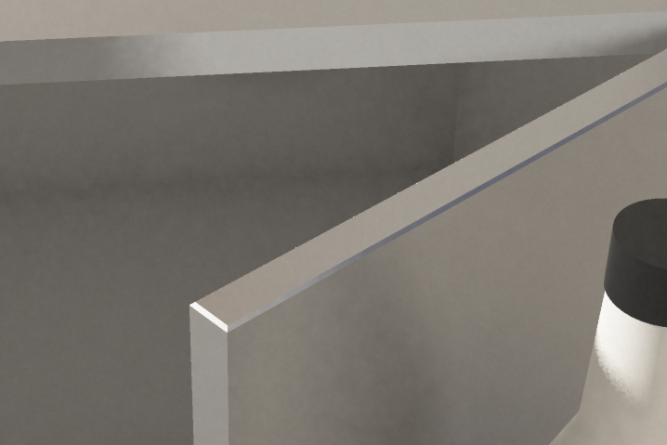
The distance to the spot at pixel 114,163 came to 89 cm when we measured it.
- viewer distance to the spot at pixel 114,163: 89 cm
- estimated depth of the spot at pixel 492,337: 47 cm
